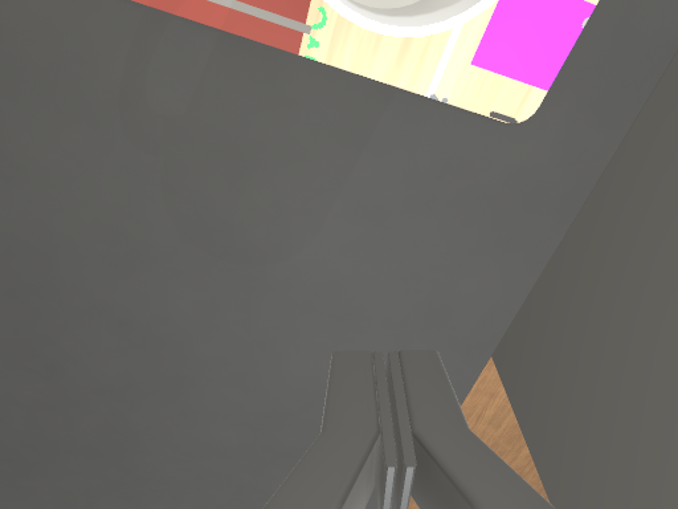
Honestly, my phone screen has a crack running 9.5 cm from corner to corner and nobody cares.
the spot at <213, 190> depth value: 26 cm
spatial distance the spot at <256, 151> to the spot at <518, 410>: 77 cm
